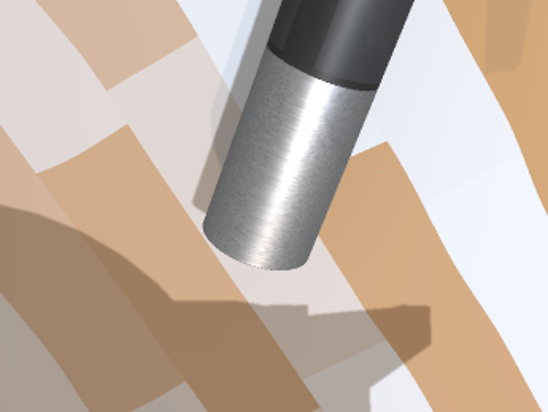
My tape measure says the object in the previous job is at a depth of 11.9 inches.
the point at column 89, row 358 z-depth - 7.3 inches
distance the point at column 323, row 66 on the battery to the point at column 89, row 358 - 3.6 inches
